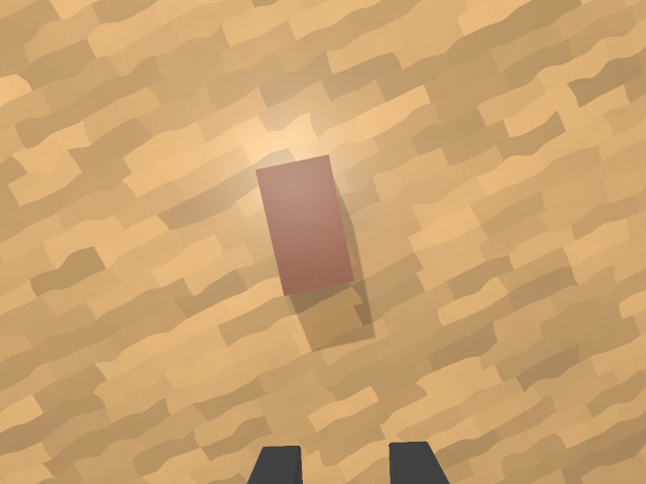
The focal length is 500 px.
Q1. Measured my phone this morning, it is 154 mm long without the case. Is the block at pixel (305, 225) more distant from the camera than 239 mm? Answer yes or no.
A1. no

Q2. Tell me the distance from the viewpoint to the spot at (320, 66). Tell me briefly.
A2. Depth: 206 mm.

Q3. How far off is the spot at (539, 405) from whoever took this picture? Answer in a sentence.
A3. It's roughly 237 mm from the lens.

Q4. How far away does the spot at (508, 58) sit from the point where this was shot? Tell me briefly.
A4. 211 mm or so.

